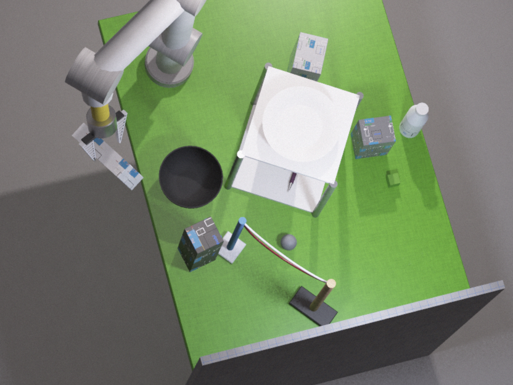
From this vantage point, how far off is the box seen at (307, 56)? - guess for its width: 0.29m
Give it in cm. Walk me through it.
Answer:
Real size ≈ 7.7 cm
Edge pixels: (291, 52), (323, 60)
Size in pixels = √((323 − 291)² + (60 − 52)²) = 33 px
Focal length ≈ 2030 px
Depth = focal length × real size ÷ size in pixels = 2030 × 7.7 ÷ 33 = 473.7 cm
